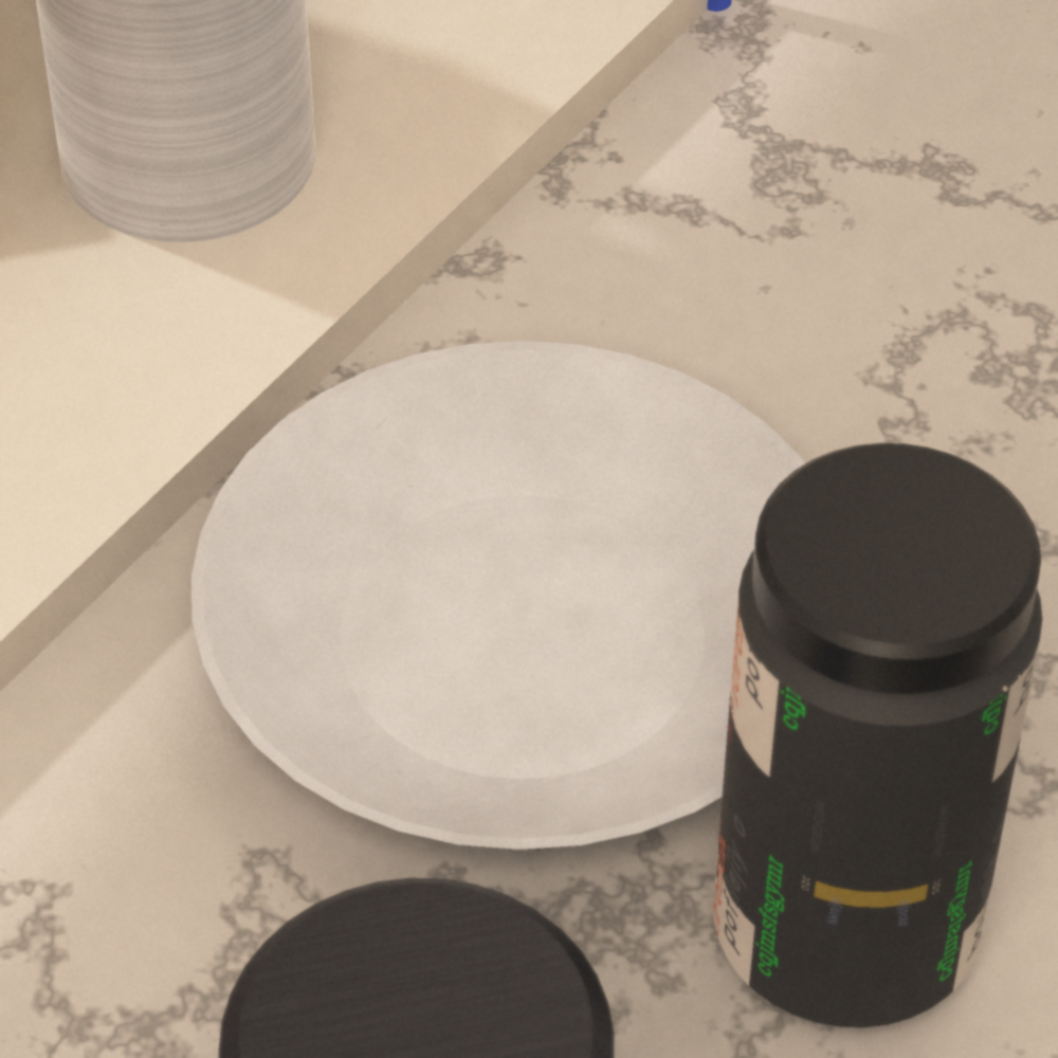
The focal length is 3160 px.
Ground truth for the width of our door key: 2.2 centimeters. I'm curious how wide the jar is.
about 6.1 centimeters
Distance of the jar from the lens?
about 62.8 centimeters
